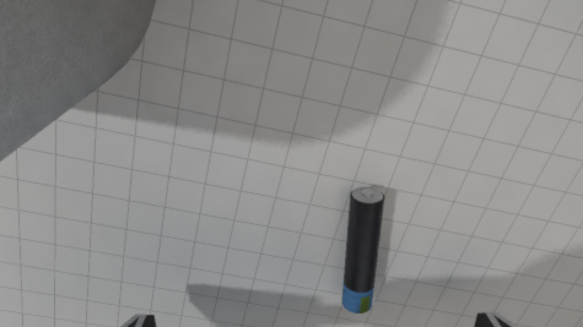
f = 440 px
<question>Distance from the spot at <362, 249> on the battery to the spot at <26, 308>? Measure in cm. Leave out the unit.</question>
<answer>12.3</answer>
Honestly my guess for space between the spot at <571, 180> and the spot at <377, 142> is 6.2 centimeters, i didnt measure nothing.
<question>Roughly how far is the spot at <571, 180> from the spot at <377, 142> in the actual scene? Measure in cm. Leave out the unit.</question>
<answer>6.5</answer>
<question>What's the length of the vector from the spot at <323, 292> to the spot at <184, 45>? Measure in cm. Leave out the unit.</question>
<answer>9.7</answer>
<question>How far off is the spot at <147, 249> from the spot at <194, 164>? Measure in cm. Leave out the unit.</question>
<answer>3.7</answer>
